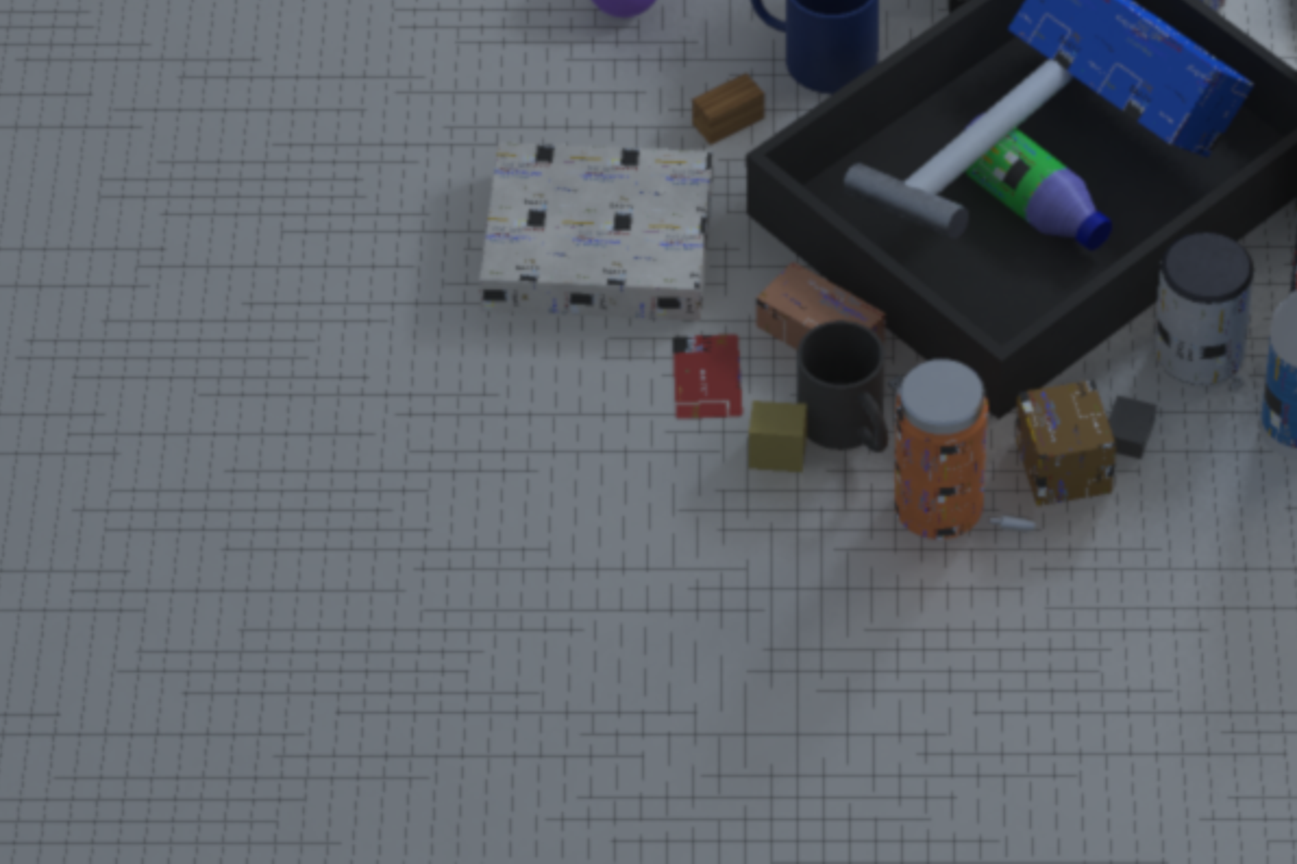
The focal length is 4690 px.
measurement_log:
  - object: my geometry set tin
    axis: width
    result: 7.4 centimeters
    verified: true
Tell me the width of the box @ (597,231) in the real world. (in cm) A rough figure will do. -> ~18 centimeters
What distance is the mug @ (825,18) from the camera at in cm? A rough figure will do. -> ~393 centimeters
